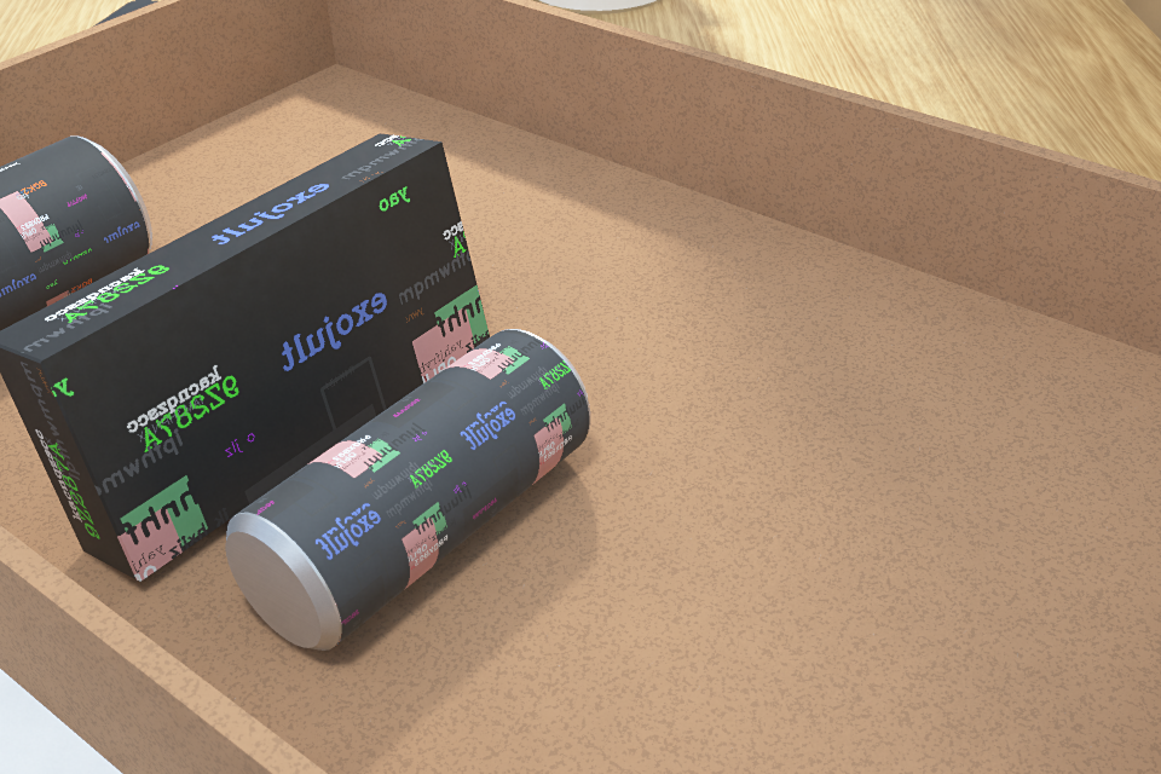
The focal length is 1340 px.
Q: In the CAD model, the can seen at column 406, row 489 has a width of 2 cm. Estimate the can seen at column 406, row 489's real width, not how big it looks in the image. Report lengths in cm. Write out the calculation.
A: Physical span = 2.0 cm (your figure)
Answer: 2.0 cm
